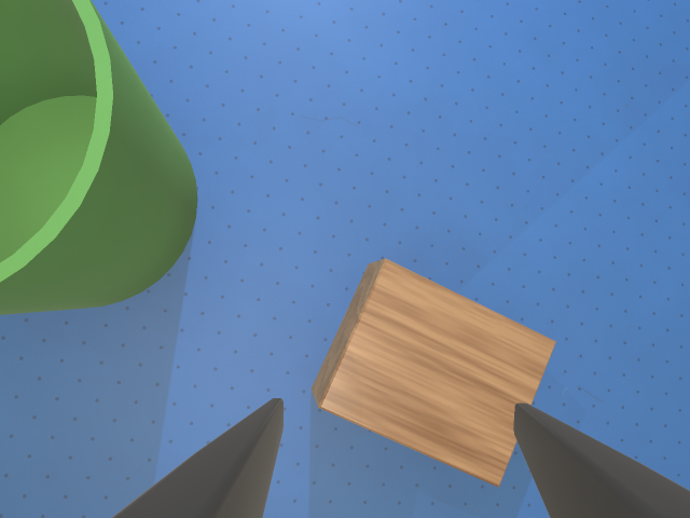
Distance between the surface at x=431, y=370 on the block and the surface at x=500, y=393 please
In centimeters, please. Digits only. 2.7
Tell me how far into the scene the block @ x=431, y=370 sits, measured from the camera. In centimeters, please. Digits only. 17.3
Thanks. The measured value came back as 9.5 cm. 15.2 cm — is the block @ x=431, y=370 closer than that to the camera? yes
